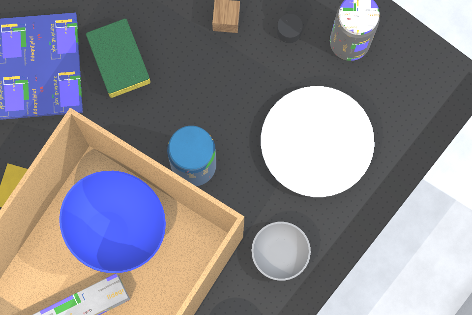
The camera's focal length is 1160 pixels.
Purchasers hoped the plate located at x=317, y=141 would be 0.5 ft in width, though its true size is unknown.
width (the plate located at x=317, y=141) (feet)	0.6
